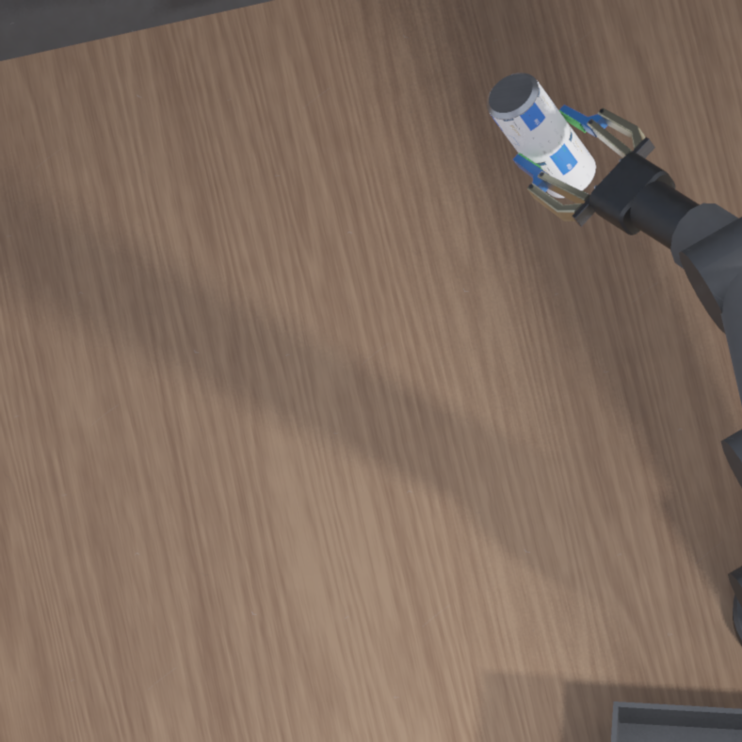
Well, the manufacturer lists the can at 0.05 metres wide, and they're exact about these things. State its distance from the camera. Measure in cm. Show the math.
Real size ≈ 5.0 cm (given)
Opposite edges: (518, 152), (564, 118)
Apparent size = √((564 - 518)² + (152 - 118)²) = 57 px
Focal length ≈ 5640 px
Distance = focal length · real size / apparent size = 5640 · 5.0 / 57 = 494.7 cm
